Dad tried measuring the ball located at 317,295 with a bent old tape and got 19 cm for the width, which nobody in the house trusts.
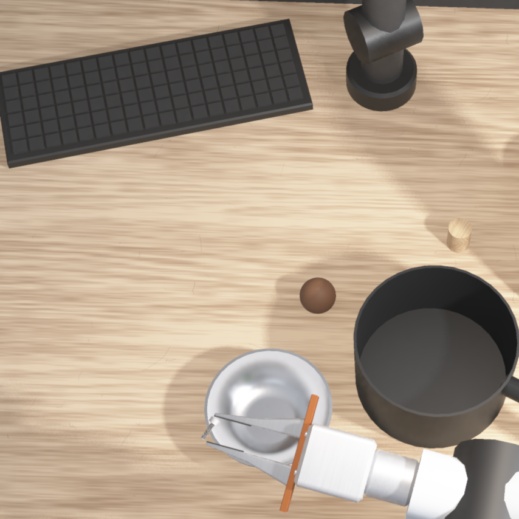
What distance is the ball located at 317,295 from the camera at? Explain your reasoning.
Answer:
True size ≈ 3.9 cm
Endpoints: (301, 303), (334, 287)
Size in the image = √((334 − 301)² + (303 − 287)²) = 37 px
Focal length ≈ 1420 px
Distance = focal length × true size / size in the image = 1420 × 3.9 / 37 = 149.7 cm
